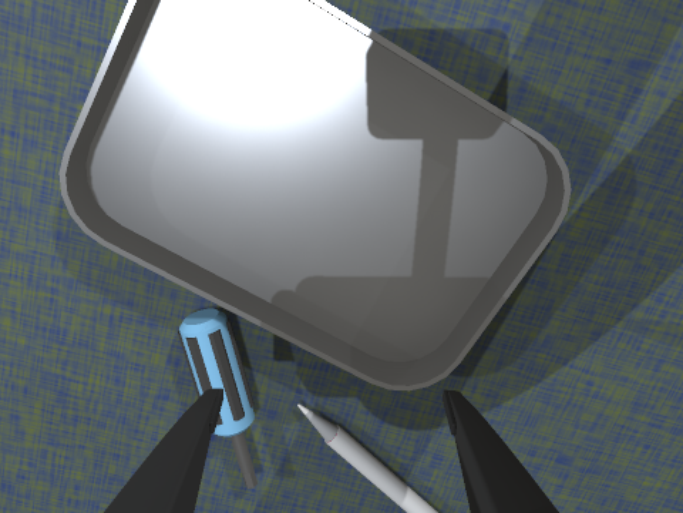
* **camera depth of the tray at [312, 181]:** 29 centimeters
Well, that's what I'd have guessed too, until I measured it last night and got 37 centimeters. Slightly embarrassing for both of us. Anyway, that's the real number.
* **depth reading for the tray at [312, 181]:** 37 centimeters
